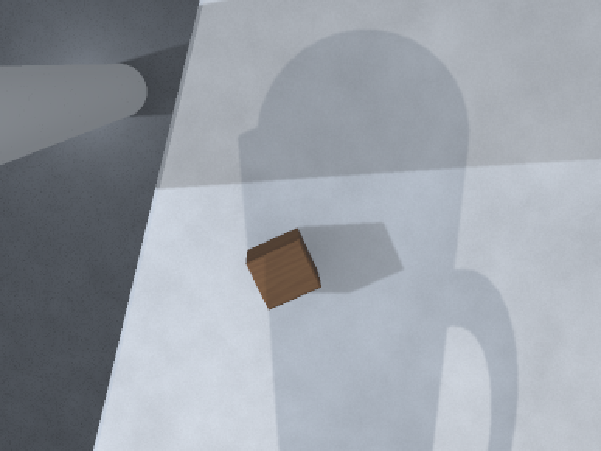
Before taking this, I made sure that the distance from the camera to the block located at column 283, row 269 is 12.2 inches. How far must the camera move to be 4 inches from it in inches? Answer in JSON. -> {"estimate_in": 8.2}
